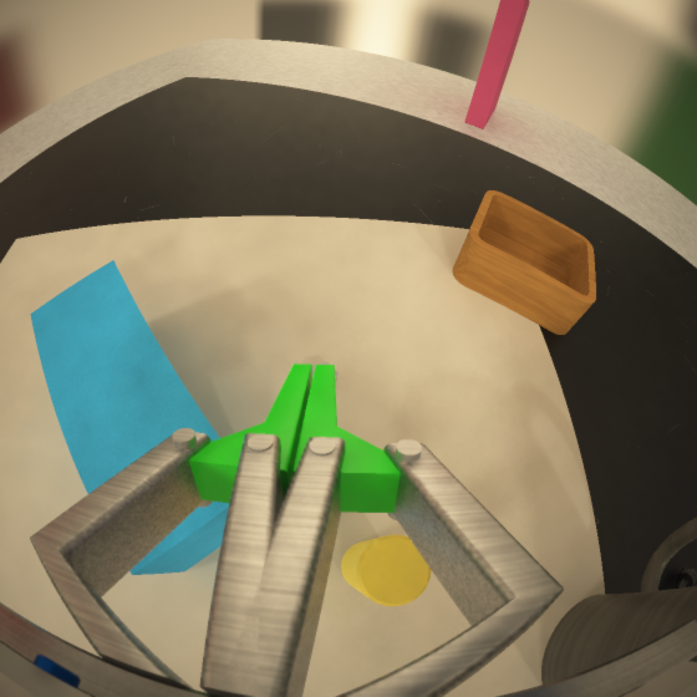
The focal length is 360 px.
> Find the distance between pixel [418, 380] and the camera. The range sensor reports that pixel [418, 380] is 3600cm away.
3600cm can't be right. It looks like about 18.3cm.
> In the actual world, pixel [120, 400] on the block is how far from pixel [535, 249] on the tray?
28.7cm
